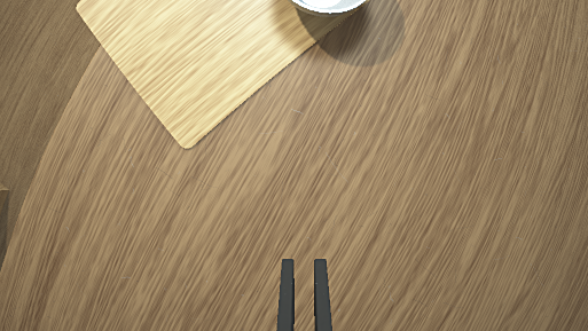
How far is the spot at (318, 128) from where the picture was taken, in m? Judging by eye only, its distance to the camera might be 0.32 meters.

About 0.38 meters

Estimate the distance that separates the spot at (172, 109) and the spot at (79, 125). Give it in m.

About 0.11 meters

